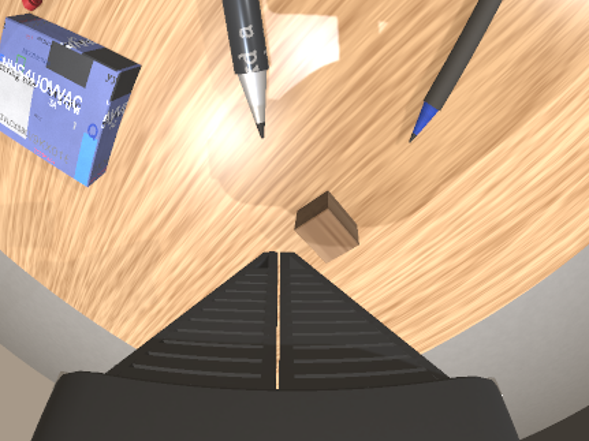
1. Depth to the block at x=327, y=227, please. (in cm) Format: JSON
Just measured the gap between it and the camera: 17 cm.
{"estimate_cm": 17}
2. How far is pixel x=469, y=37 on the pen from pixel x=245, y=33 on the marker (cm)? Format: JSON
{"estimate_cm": 10}
